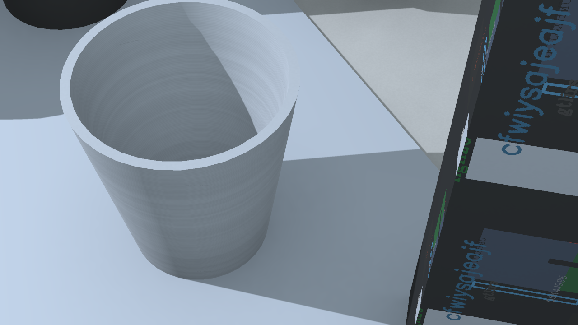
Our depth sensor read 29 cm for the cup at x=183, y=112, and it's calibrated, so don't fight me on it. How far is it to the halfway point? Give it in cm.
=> Going by the figure you gave, it's 14.5 cm.
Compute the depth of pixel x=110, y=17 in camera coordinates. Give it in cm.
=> That's 25.5 cm.
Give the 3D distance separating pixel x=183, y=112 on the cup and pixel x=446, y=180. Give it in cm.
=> I get 12.3 cm.
